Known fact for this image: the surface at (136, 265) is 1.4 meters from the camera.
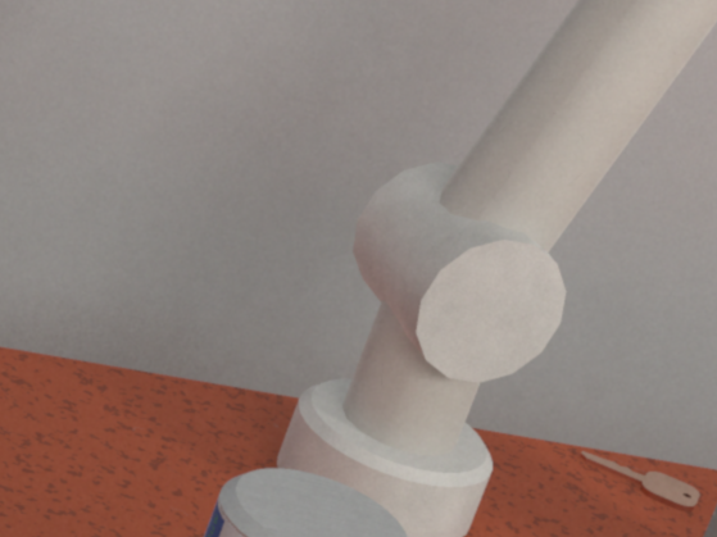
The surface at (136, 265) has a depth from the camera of 1.4 meters.
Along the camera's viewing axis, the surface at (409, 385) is 1.21 meters out.
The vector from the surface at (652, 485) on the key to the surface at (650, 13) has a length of 0.21 meters.
